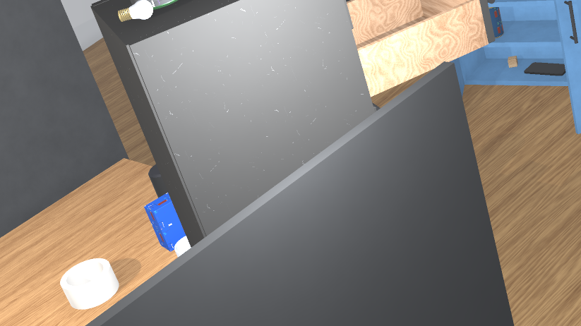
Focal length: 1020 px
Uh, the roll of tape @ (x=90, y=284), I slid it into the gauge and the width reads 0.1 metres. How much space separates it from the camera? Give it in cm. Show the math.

Actual size = 10.0 cm (given)
Opposite edges: (66, 295), (113, 272)
Size in pixels = sqrt((113 - 66)^2 + (295 - 272)^2) = 52 px
Distance from the camera = focal length * actual size / size in pixels = 1020 * 10.0 / 52 = 196.2 cm
